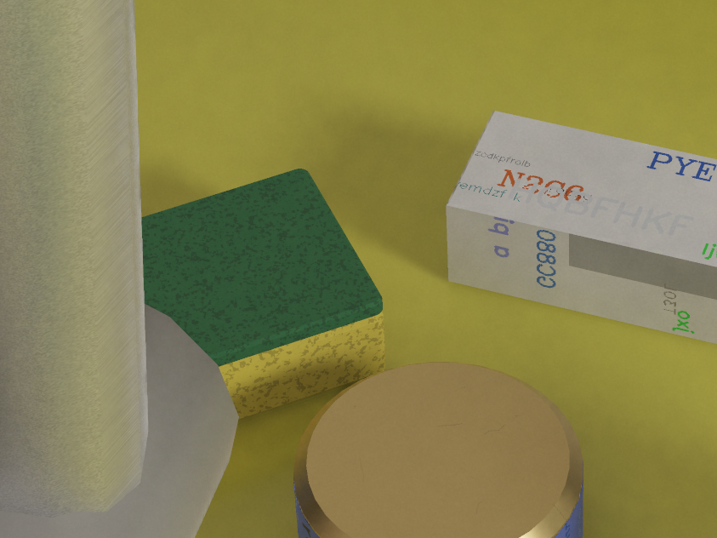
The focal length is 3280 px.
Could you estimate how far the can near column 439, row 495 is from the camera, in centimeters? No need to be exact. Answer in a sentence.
The camera is 95 centimeters from the can near column 439, row 495.
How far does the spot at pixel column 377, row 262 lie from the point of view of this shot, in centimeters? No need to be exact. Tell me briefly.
107 centimeters or so.
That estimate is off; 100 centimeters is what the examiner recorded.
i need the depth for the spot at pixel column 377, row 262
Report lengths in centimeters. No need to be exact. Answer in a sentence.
That's 100 centimeters.
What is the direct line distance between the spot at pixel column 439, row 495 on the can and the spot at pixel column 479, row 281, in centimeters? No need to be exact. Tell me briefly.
Straight line: 11 centimeters.
